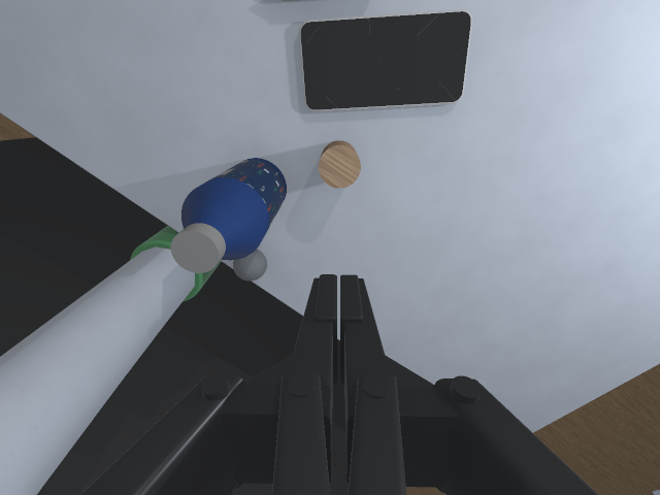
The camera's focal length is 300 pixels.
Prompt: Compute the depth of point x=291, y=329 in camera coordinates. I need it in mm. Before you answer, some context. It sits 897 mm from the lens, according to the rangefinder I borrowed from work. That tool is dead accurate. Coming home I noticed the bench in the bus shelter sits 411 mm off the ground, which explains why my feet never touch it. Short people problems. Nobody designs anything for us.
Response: 897

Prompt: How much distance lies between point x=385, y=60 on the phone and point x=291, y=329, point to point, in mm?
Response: 769

